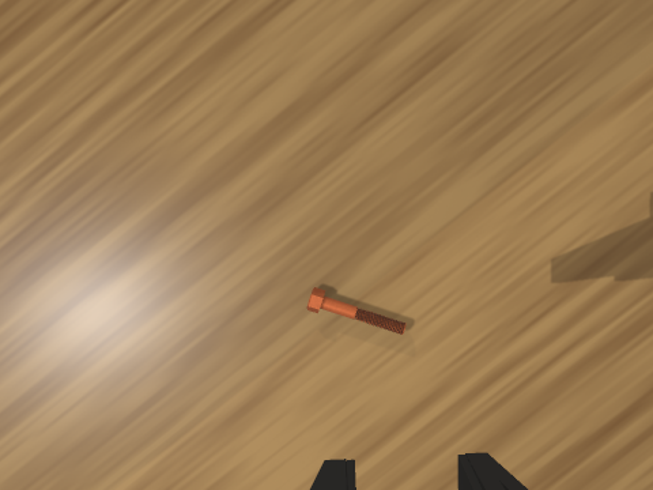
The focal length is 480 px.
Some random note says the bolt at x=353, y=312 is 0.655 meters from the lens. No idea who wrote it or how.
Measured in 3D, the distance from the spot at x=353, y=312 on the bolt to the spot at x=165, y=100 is 0.125 meters.
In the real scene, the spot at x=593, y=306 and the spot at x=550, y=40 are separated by 0.12 meters, point to point.
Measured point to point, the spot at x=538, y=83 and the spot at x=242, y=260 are 0.153 meters apart.
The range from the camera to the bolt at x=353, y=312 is 0.208 meters.
